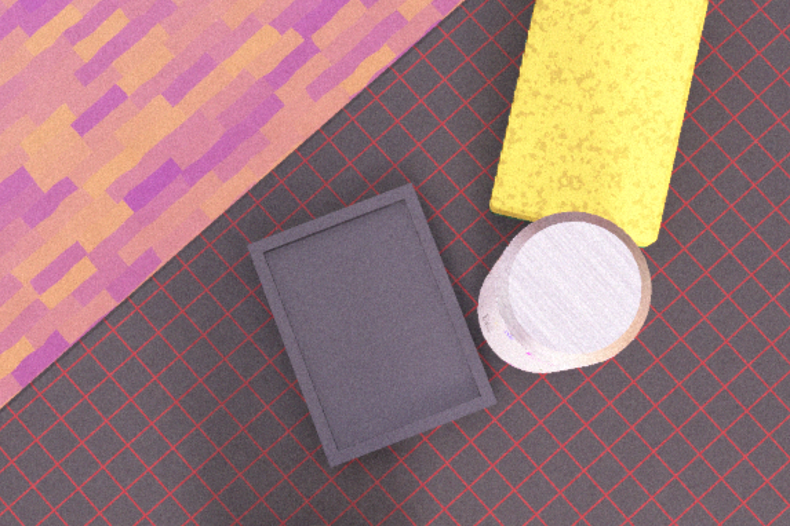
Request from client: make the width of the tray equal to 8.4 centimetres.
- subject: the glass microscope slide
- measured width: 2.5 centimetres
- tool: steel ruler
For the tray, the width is 7.3 centimetres.
